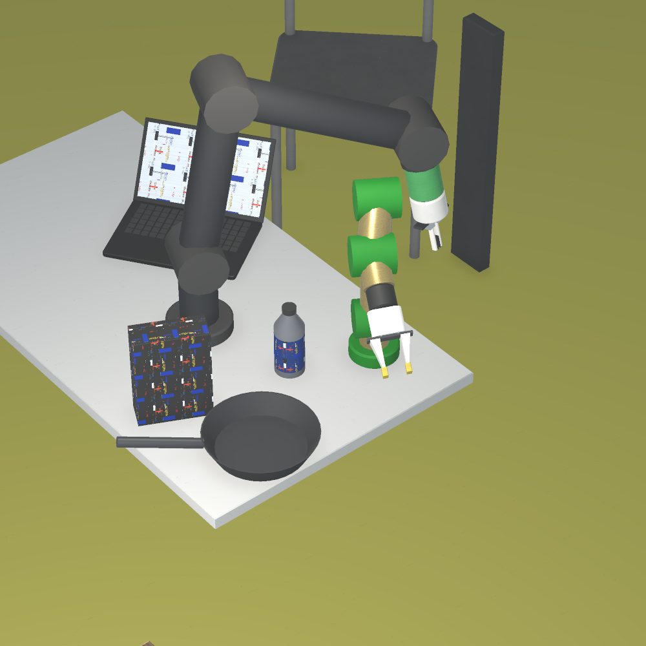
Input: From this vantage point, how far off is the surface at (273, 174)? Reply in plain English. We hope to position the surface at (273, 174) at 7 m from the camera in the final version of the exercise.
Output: The distance from the camera to the surface at (273, 174) is 5.9 m.
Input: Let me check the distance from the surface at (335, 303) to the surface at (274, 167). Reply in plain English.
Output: Going straight from the surface at (335, 303) to the surface at (274, 167) covers 1.2 m.
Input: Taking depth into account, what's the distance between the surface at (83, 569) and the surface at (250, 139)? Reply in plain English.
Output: Taking depth into account, the surface at (83, 569) and the surface at (250, 139) are 1.1 m apart.
